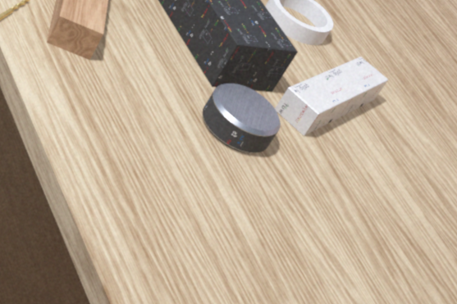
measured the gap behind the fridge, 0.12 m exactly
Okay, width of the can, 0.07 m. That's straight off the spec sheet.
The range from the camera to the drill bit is 1.05 m.
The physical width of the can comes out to 0.07 m.
